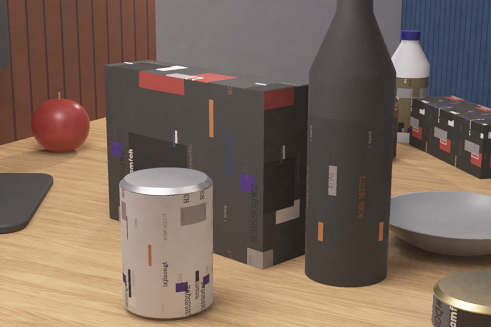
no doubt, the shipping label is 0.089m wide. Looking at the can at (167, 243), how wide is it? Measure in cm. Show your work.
Distance from the camera: about 73.7 cm
Opposite edges: (121, 244), (212, 243)
Span in pixels = sqrt((212 - 121)^2 + (244 - 243)^2) = 91 px
Focal length: about 920 px
Physical span = distance from the camera * span in pixels / focal length = 73.7 * 91 / 920 = 7.3 cm
